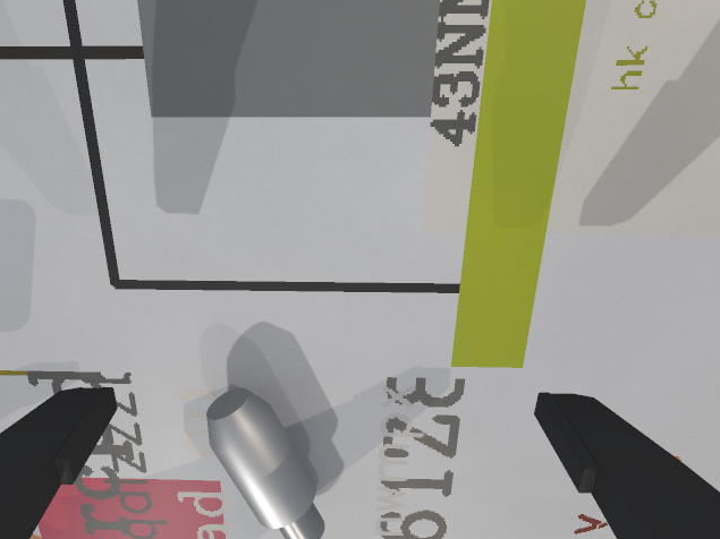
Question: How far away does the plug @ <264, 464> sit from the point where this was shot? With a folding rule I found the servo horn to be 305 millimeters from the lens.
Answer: 114 millimeters

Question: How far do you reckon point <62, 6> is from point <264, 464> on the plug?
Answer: 105 millimeters

